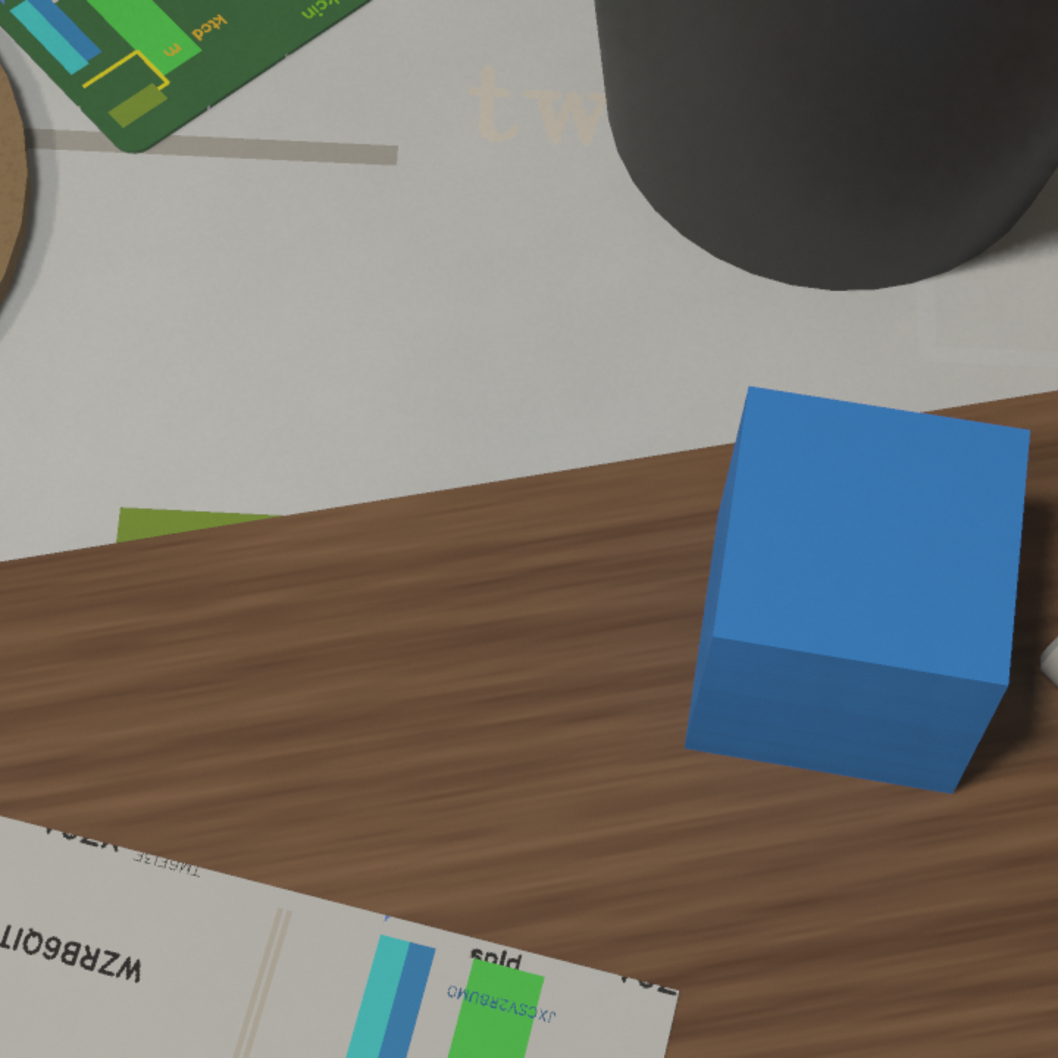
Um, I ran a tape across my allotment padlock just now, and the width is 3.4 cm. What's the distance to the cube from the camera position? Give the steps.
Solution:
Actual size ≈ 3.4 cm
Endpoints: (709, 567), (1013, 615)
Apparent size = √((1013 - 709)² + (615 - 567)²) = 308 px
Focal length ≈ 2630 px
Depth = focal length · actual size / apparent size = 2630 · 3.4 / 308 = 29.0 cm
